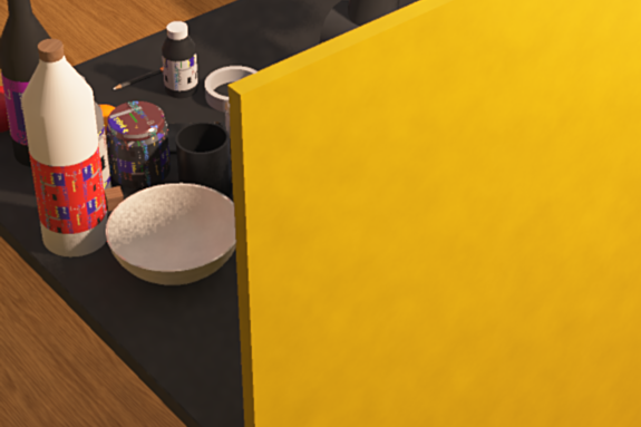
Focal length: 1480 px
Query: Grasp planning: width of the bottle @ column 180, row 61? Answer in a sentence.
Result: I'd put it at 0.05 metres.
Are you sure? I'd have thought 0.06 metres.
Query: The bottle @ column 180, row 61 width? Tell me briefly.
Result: Looks like 0.05 metres.
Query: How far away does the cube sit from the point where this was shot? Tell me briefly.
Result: Roughly 2.06 metres.
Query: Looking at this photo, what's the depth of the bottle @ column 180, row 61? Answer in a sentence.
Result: That's 2.25 metres.
